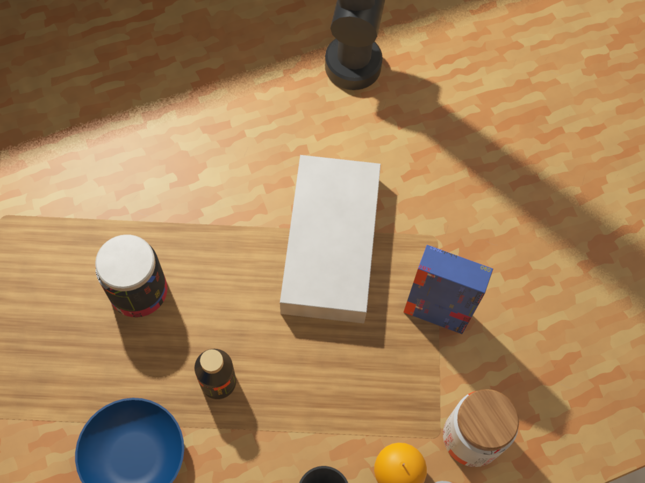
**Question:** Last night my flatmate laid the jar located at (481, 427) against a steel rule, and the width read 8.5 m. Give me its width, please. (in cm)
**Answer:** I think there's been a mix-up: it looks like 8.5 cm, not 8.5 m.

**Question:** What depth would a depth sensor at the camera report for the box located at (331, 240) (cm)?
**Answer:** Estimated at 132.7 cm.

